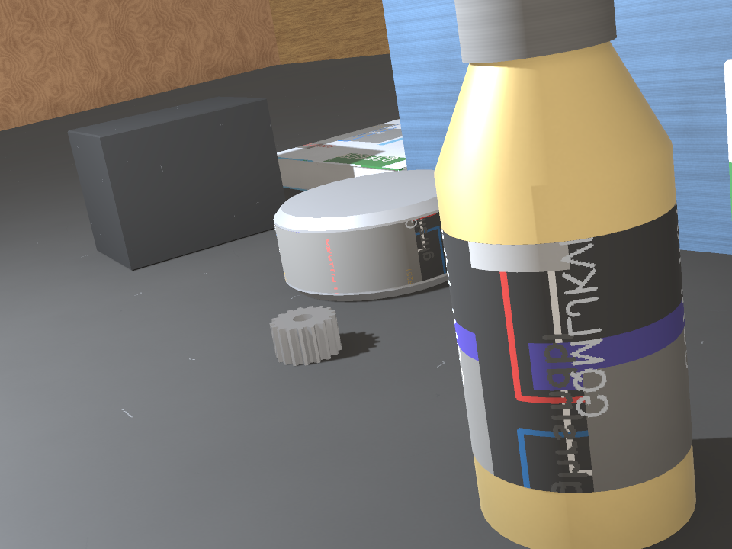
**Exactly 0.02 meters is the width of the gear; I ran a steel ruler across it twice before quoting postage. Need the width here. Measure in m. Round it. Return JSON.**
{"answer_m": 0.02}

